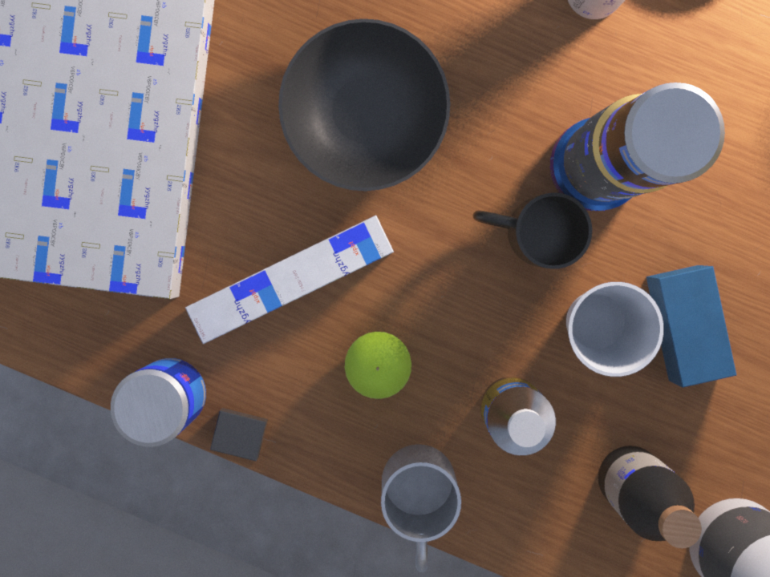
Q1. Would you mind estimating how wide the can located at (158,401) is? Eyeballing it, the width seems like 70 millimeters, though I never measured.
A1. The physical width of the can located at (158,401) comes out to 64 millimeters.

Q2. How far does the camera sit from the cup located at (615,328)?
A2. The depth of the cup located at (615,328) is 1286 millimeters.

